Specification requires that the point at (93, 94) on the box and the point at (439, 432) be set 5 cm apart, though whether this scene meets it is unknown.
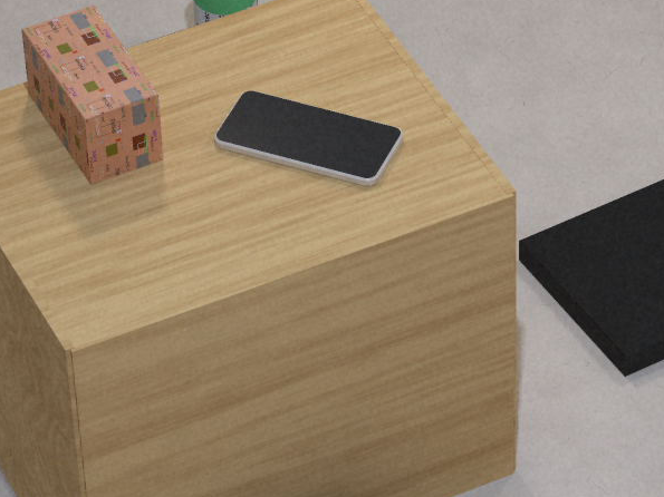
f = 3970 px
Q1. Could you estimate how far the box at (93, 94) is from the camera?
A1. 329 cm.

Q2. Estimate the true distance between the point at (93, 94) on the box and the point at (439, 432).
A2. 44 cm.

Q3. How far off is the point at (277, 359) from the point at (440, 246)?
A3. 16 cm.

